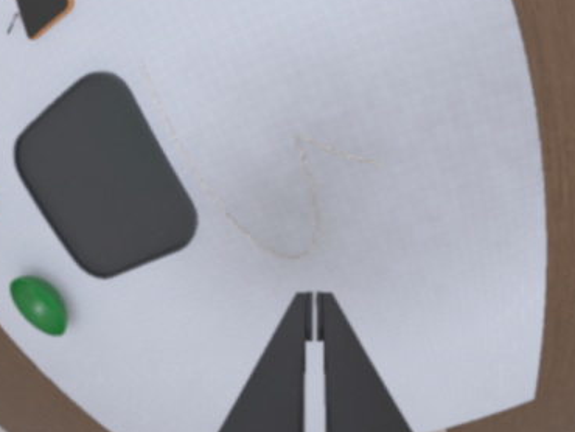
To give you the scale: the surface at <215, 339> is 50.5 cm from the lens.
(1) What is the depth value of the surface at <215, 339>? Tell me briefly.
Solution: According to the information above, 50.5 cm.
